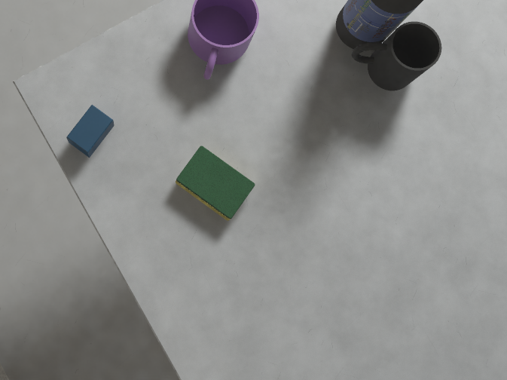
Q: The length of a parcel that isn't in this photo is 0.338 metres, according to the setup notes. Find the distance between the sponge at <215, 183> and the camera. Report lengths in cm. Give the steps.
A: Real size ≈ 9.0 cm
Edge pixels: (187, 163), (242, 203)
Size in pixels = √((242 - 187)² + (203 - 163)²) = 68 px
Focal length ≈ 770 px
Distance from the camera = focal length · real size / size in pixels = 770 · 9.0 / 68 = 101.9 cm
